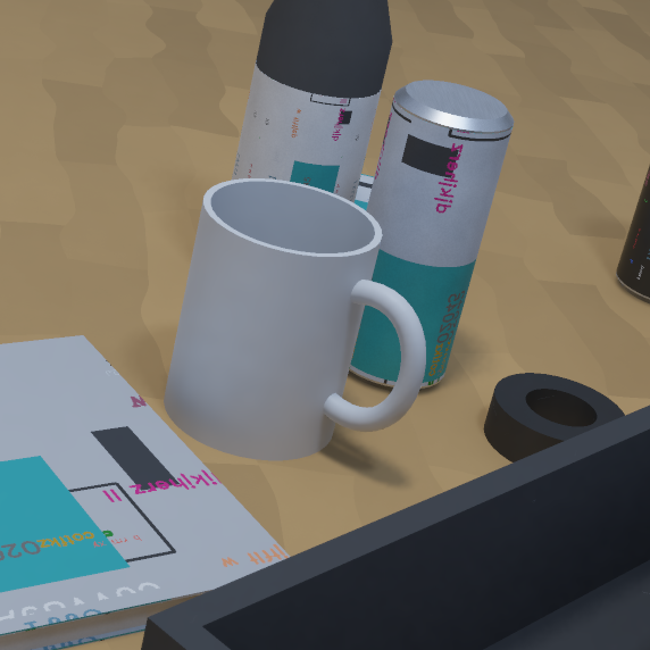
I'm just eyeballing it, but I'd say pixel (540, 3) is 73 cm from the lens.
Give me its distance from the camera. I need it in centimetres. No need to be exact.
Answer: 147
